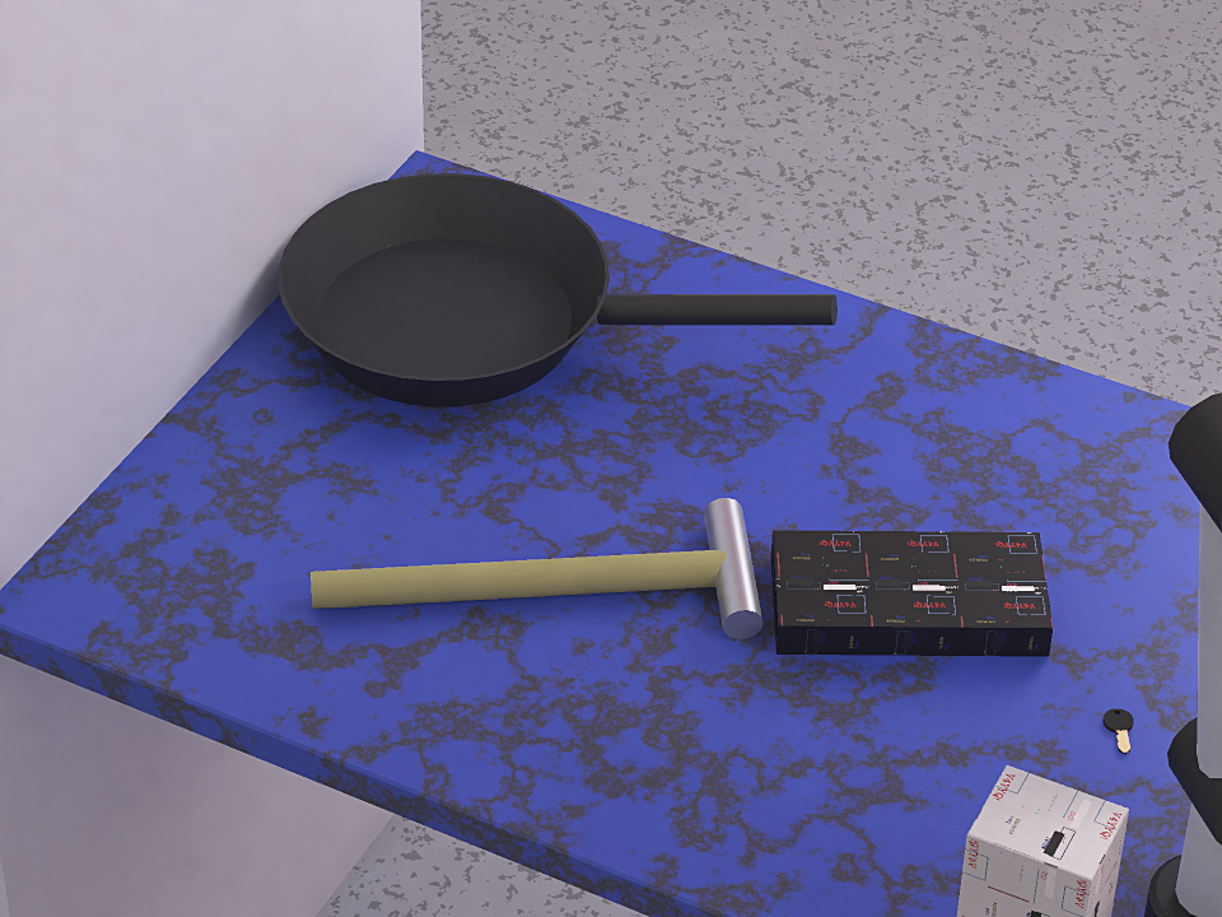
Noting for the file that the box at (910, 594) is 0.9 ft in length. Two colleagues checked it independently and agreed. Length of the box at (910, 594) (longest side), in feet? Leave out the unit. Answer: 0.9
